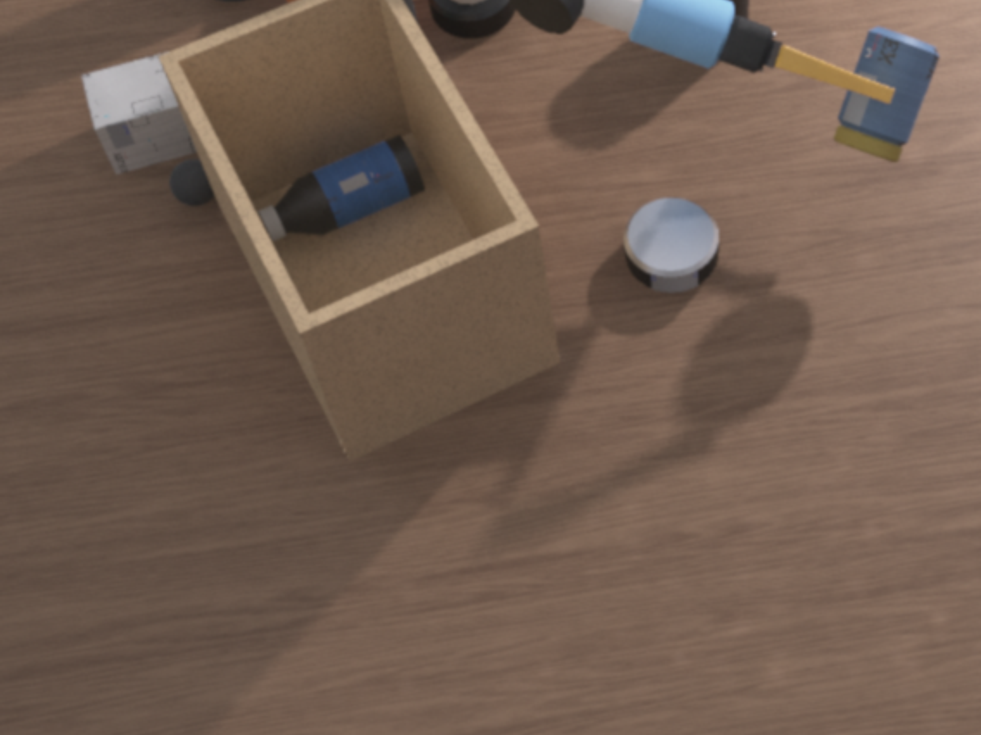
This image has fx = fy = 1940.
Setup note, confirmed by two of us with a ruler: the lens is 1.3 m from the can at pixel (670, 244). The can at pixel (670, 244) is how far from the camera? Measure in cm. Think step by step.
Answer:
Depth = 130.0 cm (given)
So the depth is 130.0 cm.
